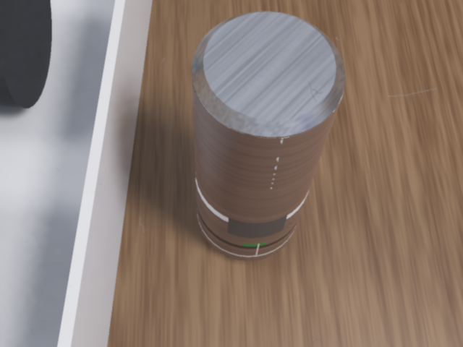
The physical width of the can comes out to 0.05 m.
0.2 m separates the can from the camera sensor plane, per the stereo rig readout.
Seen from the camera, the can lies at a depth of 0.2 m.
